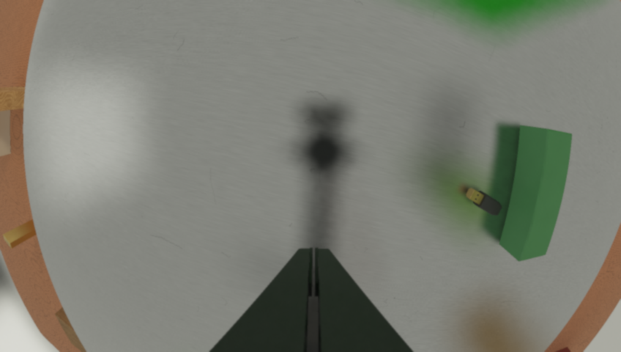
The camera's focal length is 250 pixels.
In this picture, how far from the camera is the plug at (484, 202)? 0.155 m
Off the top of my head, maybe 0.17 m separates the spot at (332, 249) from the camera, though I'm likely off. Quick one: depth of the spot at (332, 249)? 0.185 m
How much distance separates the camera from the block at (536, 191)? 0.132 m
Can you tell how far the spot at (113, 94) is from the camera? 0.163 m
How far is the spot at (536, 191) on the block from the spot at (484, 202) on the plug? 0.047 m
